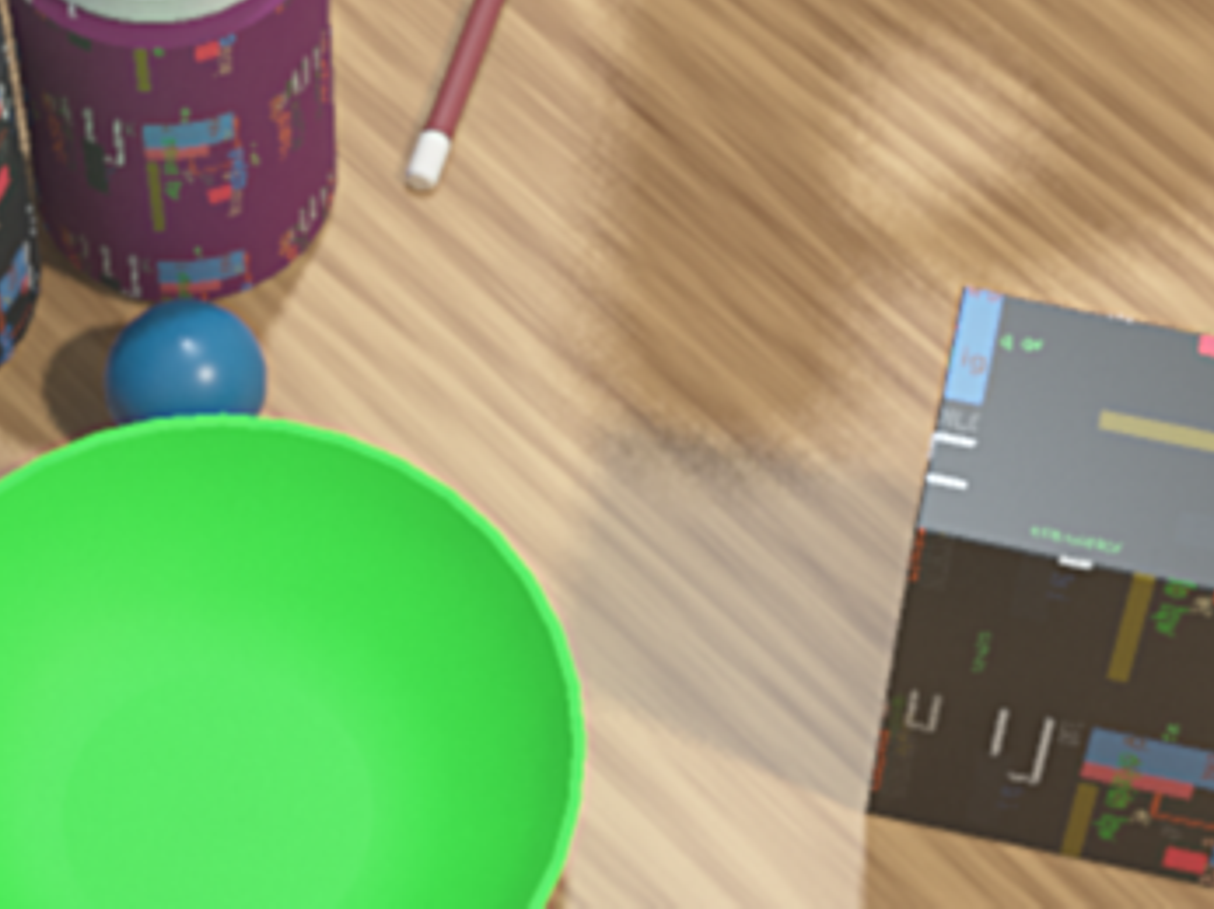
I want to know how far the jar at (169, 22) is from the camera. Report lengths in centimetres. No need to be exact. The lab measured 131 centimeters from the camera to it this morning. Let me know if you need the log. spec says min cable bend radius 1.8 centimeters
131 centimeters
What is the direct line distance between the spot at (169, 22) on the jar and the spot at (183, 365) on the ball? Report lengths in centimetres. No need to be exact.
approx. 12 centimeters
